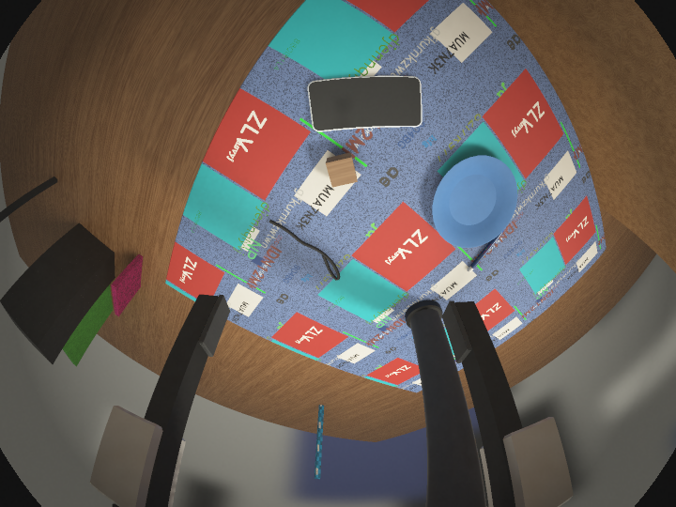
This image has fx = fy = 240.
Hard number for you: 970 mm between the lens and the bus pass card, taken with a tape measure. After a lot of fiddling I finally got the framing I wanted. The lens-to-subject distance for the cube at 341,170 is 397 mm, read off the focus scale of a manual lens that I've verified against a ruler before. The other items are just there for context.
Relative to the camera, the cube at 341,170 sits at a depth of 397 mm.
